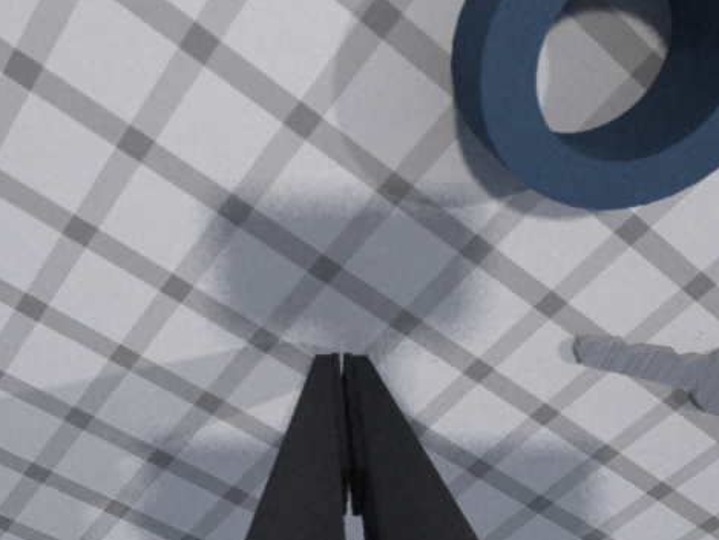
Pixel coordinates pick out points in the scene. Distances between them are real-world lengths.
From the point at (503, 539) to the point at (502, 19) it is 148 mm.
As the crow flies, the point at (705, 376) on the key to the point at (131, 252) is 138 mm.
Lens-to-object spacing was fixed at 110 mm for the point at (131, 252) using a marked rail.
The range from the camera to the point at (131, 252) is 110 mm.
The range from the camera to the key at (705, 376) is 135 mm.
